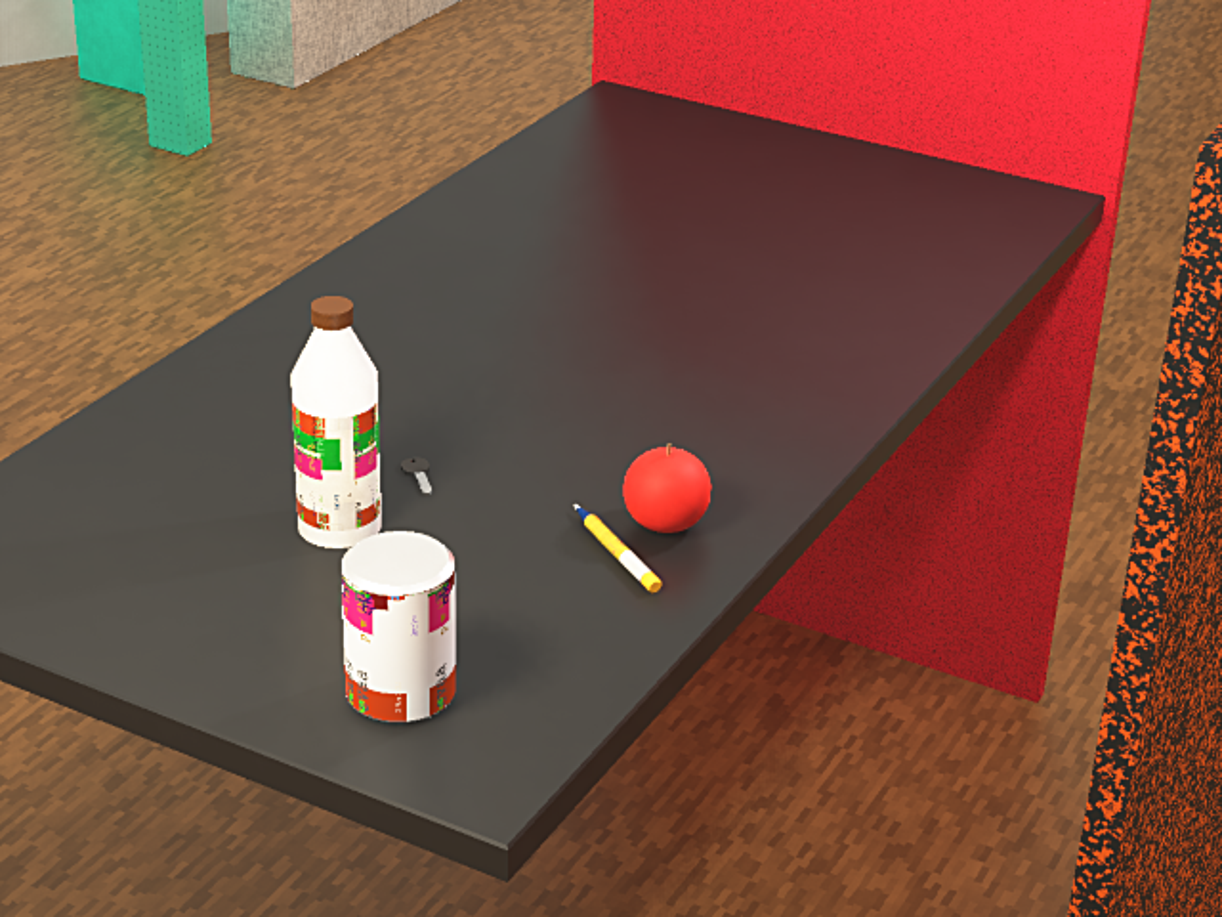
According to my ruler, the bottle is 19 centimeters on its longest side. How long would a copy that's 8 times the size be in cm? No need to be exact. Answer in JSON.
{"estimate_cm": 152}

